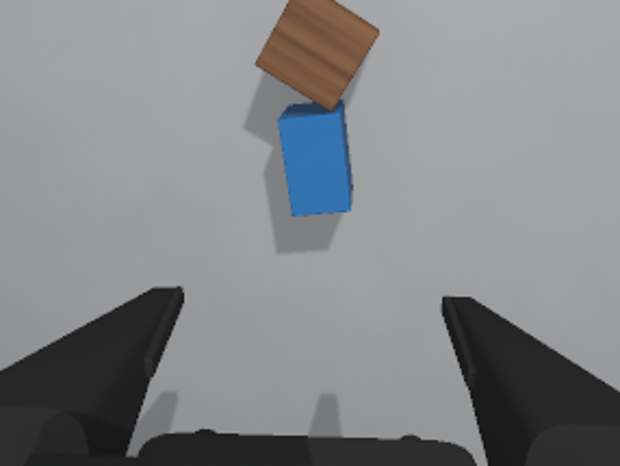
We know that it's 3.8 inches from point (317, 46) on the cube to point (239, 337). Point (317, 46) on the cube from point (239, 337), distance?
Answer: 3.8 inches
